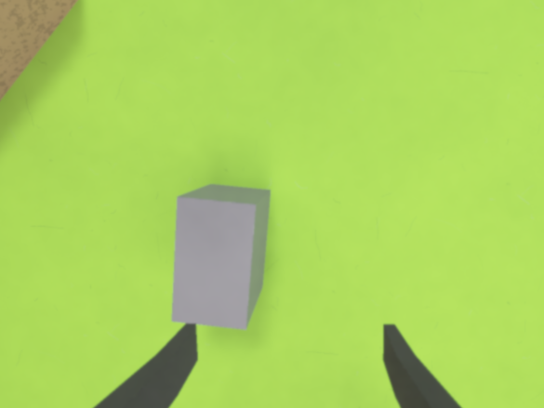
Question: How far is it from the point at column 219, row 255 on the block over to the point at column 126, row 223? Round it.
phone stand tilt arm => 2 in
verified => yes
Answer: 4 in.

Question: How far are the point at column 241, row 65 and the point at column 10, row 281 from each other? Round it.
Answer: 9 in.

